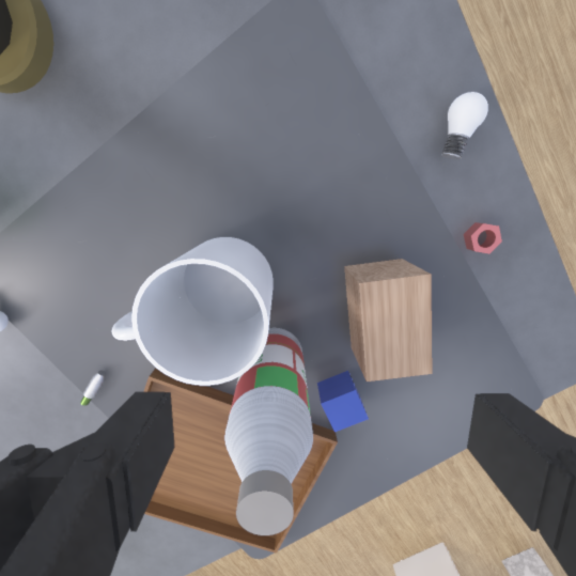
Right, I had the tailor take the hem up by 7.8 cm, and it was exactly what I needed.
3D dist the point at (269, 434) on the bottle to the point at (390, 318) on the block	13 cm
